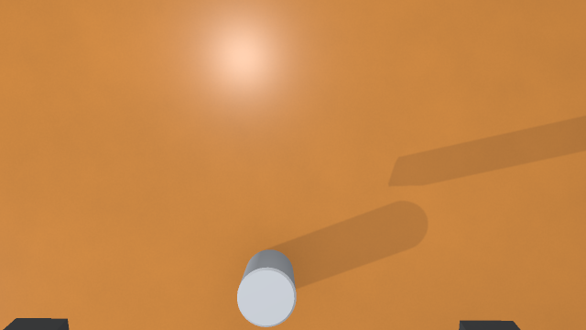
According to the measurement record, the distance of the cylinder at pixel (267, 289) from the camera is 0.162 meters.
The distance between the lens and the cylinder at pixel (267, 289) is 0.162 meters.
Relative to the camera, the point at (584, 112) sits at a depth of 0.209 meters.
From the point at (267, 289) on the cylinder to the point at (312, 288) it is 0.047 meters.
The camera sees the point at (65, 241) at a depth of 0.2 meters.
